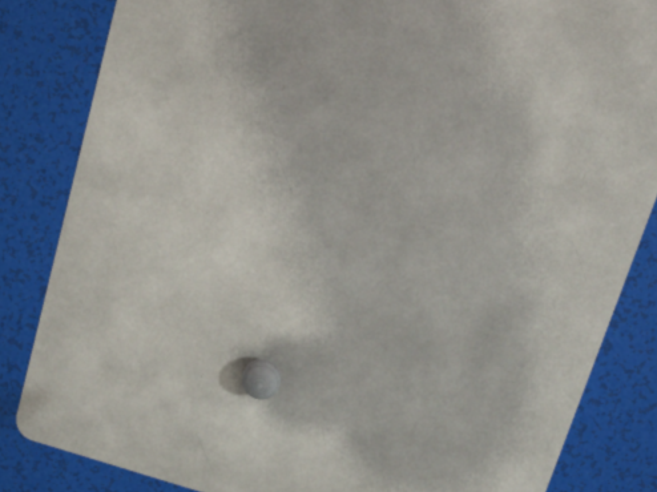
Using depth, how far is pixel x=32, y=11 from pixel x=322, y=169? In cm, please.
approximately 21.1 cm
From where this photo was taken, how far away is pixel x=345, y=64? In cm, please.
approximately 36.2 cm
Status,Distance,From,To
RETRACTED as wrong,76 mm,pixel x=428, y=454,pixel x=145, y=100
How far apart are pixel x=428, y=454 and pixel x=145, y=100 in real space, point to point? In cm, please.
approximately 30 cm
